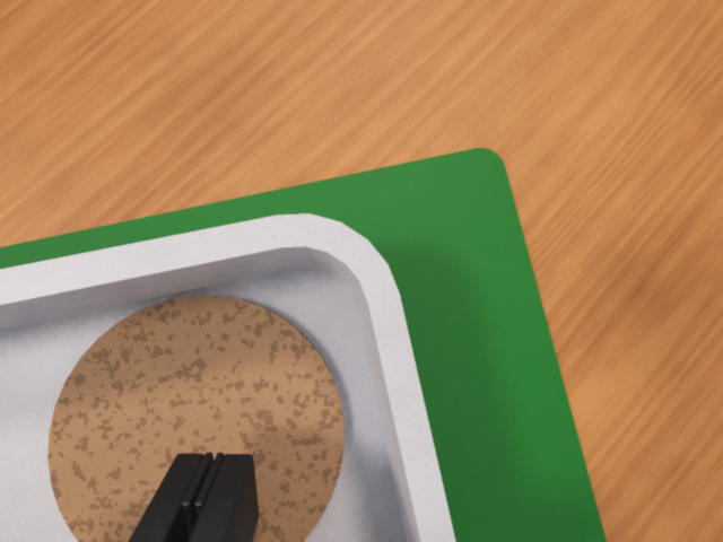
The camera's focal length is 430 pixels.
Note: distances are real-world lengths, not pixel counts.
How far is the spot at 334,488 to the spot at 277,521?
Estimated: 1.9 cm.

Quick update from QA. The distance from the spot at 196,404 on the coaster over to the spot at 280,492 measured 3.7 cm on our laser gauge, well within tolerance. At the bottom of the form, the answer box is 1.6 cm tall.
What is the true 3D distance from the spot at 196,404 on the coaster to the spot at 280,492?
3.7 cm

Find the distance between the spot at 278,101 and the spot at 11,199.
It comes to 9.3 cm.

